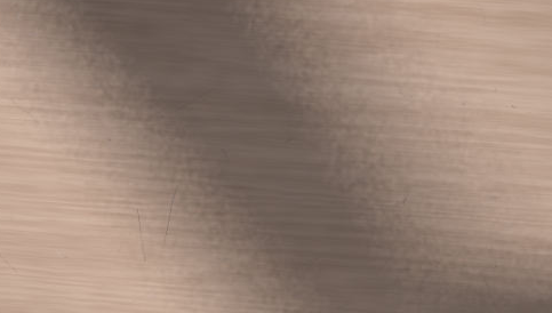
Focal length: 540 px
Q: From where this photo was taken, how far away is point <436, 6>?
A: approximately 170 mm
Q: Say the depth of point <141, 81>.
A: approximately 175 mm
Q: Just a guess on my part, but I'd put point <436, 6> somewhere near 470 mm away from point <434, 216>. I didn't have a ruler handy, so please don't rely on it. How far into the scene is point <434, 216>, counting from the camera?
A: approximately 202 mm
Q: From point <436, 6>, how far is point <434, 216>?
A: approximately 75 mm
